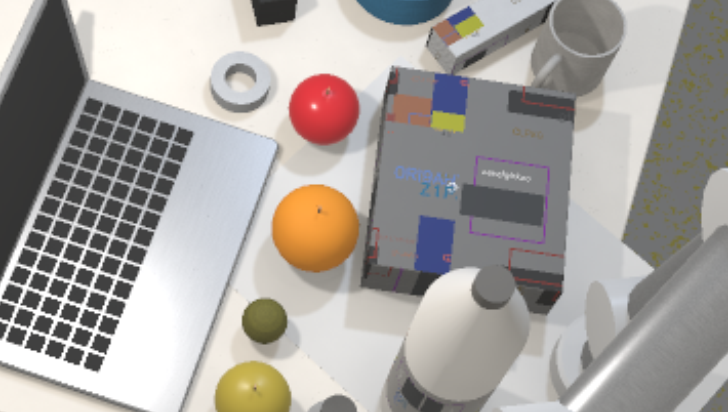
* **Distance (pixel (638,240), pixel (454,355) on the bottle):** 1.248 m
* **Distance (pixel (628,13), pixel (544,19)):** 0.095 m
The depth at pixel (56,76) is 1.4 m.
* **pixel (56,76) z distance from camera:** 1.4 m
